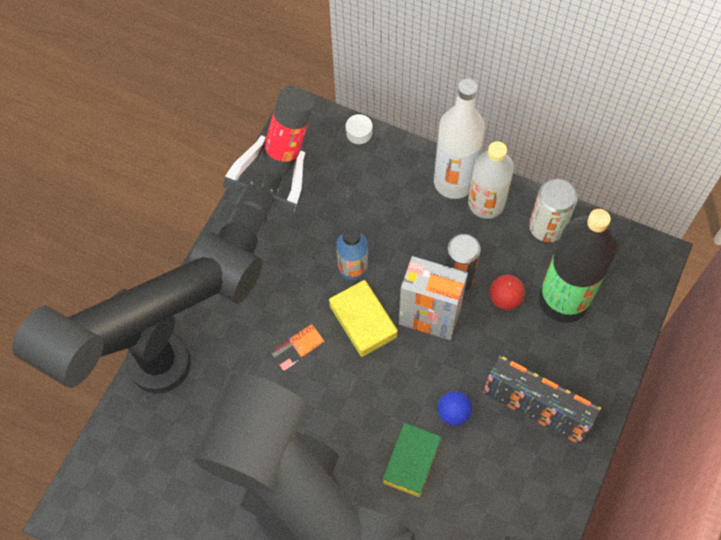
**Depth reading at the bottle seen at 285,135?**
Estimated at 1.69 metres.

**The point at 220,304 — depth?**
1.78 metres or so.

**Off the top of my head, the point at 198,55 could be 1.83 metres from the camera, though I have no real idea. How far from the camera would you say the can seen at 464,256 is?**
The depth is 1.66 metres.

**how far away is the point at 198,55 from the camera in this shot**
Maybe 3.07 metres.

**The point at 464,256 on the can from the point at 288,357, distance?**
Estimated: 0.35 metres.

